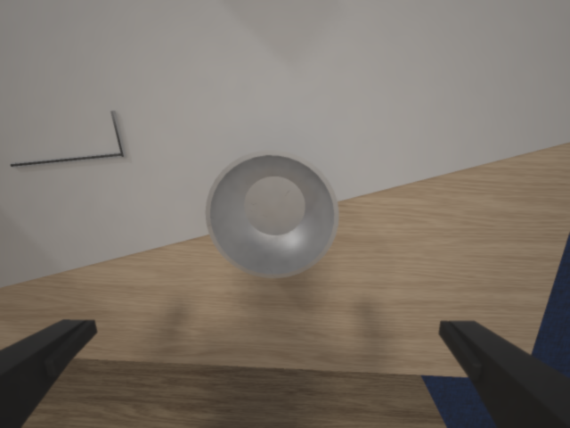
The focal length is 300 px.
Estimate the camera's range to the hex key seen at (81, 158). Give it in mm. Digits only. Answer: 216
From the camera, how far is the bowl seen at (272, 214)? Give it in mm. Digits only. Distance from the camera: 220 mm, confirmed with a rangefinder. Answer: 220
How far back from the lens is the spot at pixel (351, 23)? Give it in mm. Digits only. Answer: 188
